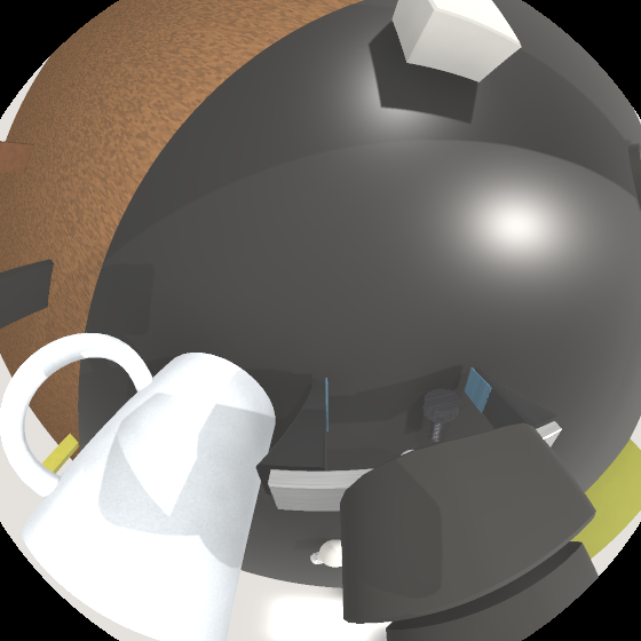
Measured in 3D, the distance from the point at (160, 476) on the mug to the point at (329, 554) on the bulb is 23.7cm.
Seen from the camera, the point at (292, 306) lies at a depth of 9.9cm.
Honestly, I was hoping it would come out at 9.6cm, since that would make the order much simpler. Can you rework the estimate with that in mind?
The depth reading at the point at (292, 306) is 9.9cm.
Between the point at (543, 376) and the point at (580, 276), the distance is 7.5cm.
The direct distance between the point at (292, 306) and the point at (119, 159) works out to 126.9cm.
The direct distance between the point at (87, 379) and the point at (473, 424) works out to 29.2cm.
